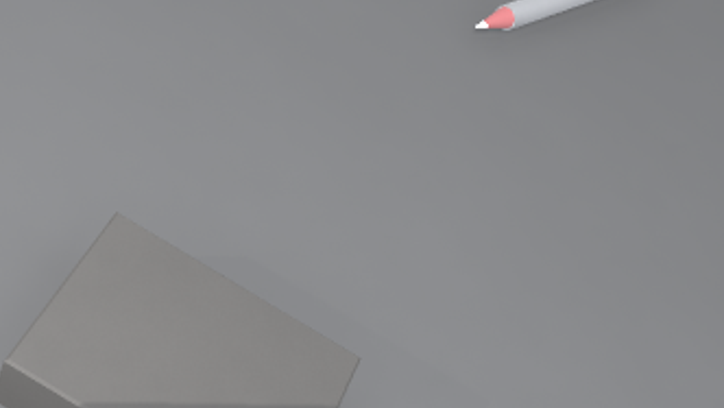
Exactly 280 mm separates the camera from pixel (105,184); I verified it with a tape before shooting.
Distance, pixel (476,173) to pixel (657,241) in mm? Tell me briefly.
Straight line: 63 mm.
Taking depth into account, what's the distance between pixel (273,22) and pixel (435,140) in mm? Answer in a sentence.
I get 63 mm.
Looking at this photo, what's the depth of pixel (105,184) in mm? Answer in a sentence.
That's 280 mm.
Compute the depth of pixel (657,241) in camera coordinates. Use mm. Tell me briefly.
356 mm from the camera.
